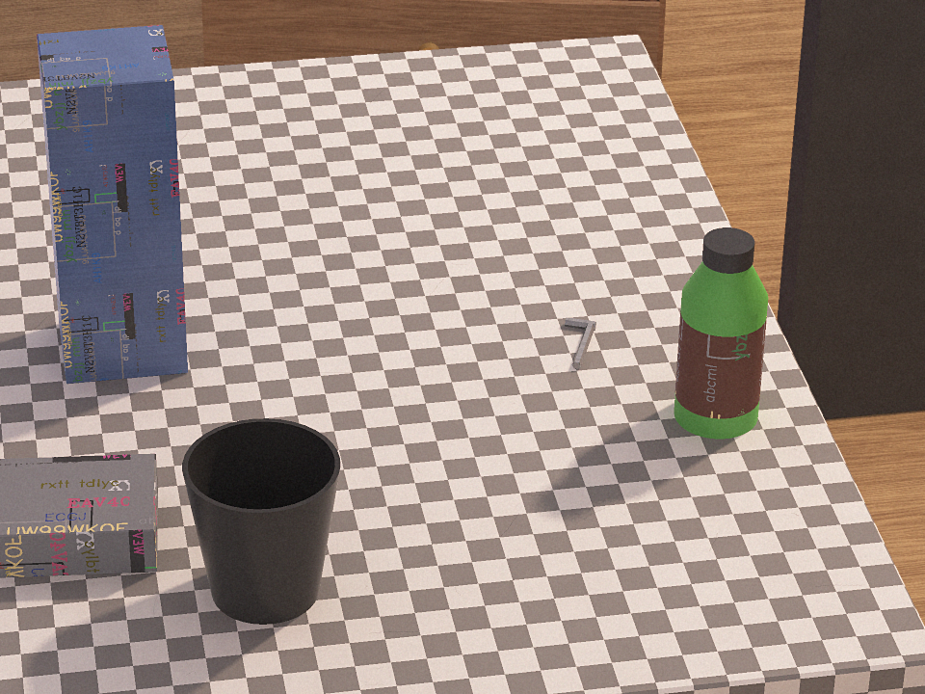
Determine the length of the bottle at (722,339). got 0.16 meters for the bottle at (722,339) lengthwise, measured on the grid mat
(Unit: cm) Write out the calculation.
True span ≈ 16.0 cm (given)
No estimate is needed, so the answer is 16.0 cm.
